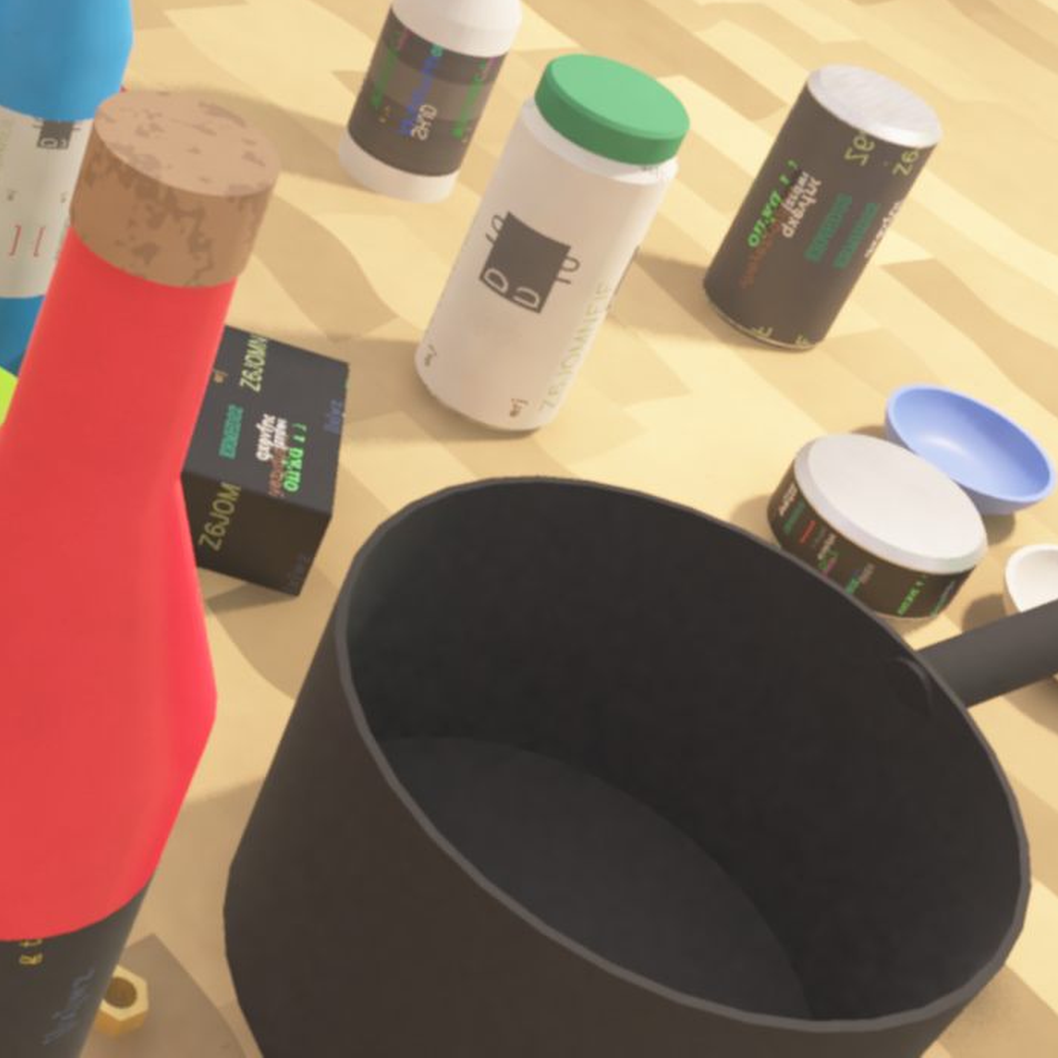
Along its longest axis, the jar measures 15 cm.
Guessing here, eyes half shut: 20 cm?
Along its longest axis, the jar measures 15 cm.
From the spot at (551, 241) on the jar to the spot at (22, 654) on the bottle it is 47 cm.
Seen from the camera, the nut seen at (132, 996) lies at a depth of 55 cm.
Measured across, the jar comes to 6 cm.
